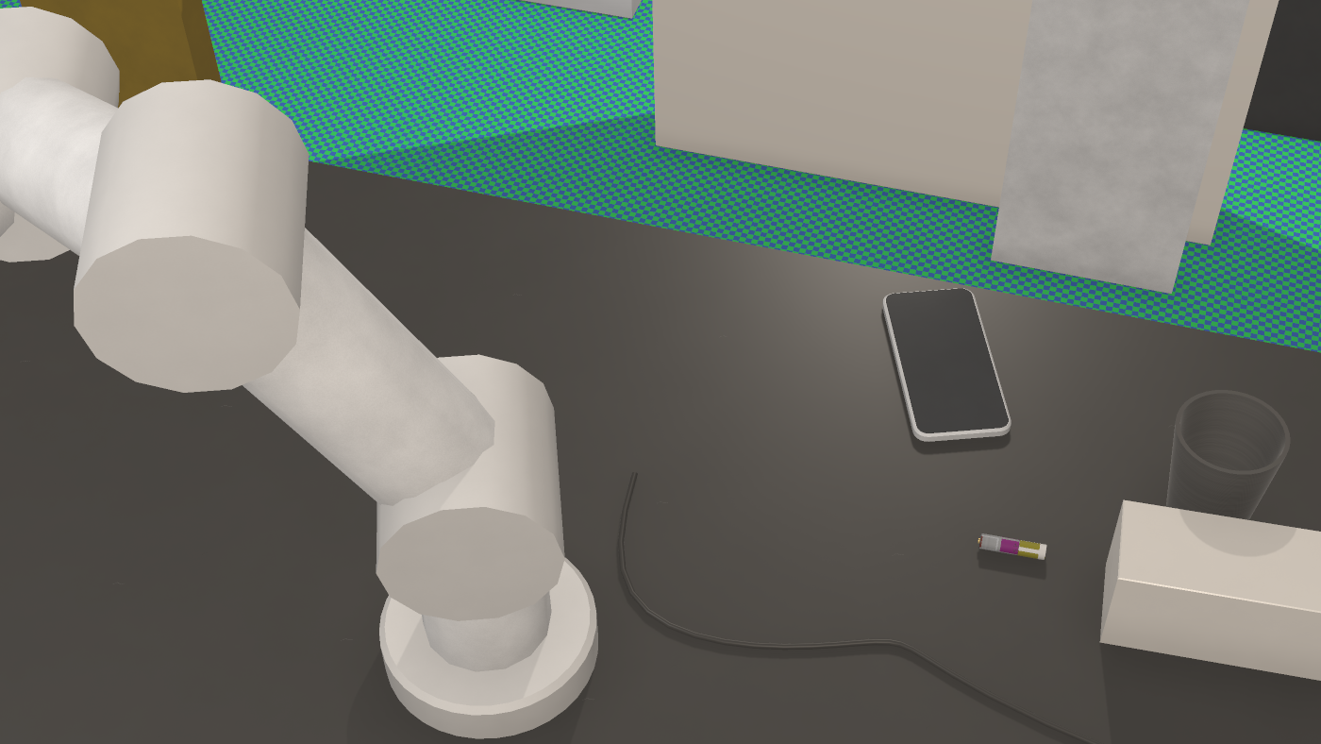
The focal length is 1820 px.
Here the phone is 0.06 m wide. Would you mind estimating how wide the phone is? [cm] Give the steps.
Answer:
Physical size = 6.0 cm (given)
No estimate is needed, so the answer is 6.0 cm.
